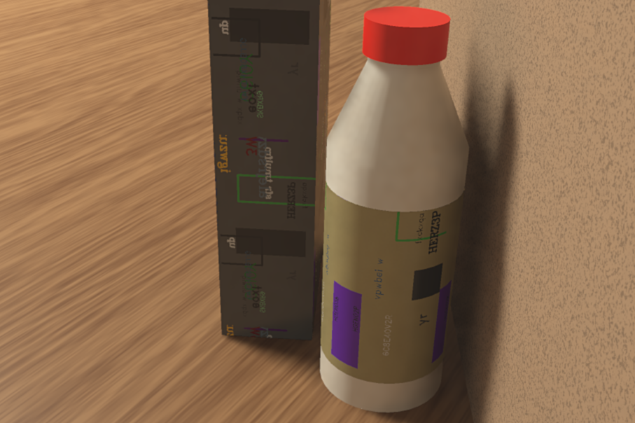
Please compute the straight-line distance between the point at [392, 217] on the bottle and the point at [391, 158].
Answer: 0.022 m
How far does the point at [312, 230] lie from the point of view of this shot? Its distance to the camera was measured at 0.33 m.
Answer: 0.33 m
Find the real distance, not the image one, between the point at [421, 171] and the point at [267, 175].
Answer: 0.077 m
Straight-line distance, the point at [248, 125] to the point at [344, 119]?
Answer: 0.048 m
